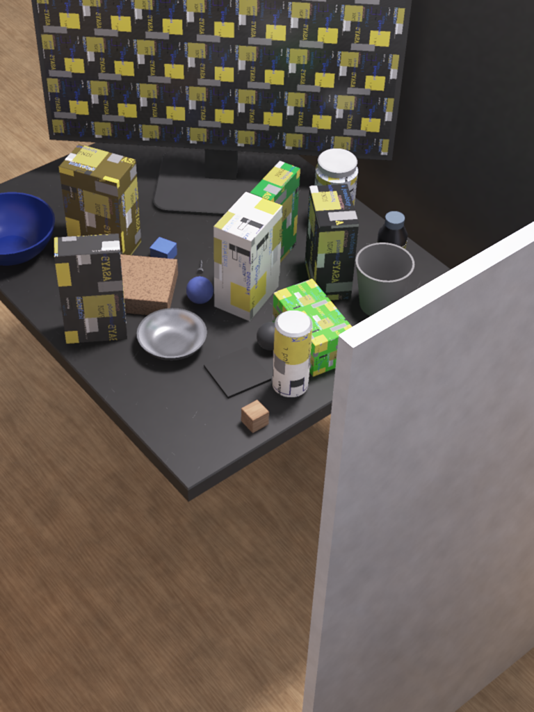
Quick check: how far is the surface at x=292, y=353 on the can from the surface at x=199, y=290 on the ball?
9.6 in.
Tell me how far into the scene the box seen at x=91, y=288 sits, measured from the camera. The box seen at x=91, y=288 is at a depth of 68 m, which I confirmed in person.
68 m can't be right. It looks like about 68.3 in.
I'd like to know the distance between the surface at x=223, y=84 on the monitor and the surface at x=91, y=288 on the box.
17.1 in.
